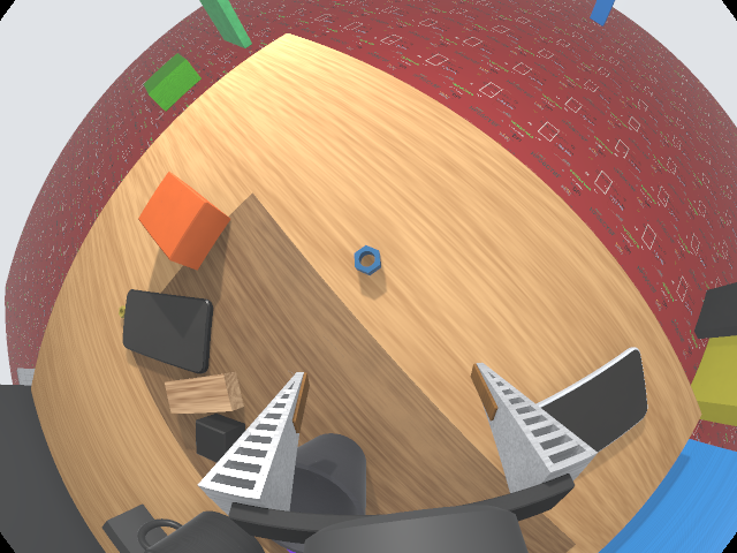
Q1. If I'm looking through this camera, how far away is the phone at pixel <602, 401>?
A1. around 159 millimeters

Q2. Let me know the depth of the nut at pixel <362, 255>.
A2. around 216 millimeters

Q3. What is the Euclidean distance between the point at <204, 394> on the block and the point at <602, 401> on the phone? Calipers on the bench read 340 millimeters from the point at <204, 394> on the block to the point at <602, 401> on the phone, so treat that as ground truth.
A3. 340 millimeters

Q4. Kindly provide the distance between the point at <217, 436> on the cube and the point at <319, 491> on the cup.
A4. around 92 millimeters

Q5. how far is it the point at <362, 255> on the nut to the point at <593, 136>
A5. around 1442 millimeters

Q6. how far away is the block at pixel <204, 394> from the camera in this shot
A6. around 196 millimeters

